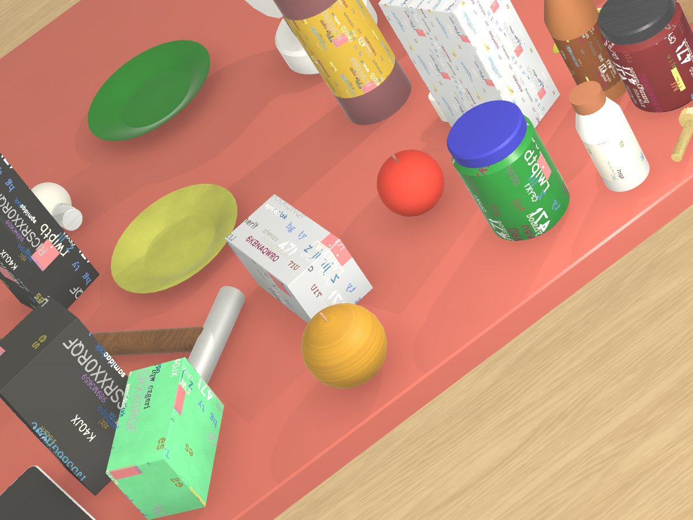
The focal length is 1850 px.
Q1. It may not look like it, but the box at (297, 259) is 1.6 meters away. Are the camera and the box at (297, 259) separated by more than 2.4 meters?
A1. no

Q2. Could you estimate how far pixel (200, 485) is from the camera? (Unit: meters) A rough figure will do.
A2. 1.5 meters

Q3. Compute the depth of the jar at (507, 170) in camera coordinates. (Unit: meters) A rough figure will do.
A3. 1.5 meters

